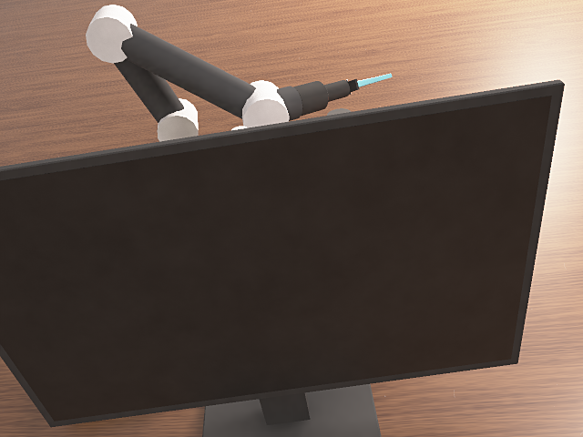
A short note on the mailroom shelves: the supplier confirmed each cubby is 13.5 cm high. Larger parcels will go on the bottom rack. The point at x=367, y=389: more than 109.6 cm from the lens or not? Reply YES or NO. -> NO
